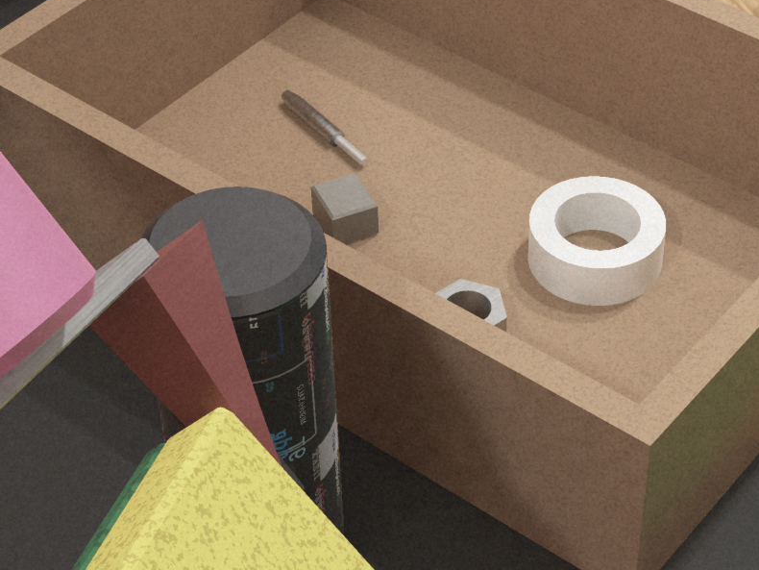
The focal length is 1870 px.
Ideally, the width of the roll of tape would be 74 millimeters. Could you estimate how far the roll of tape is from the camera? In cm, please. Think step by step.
Actual size ≈ 4.9 cm
Opposite edges: (528, 237), (664, 244)
Size in the image = √((664 − 528)² + (244 − 237)²) = 136 px
Distance from the camera = focal length × actual size / size in the image = 1870 × 4.9 / 136 = 67.4 cm
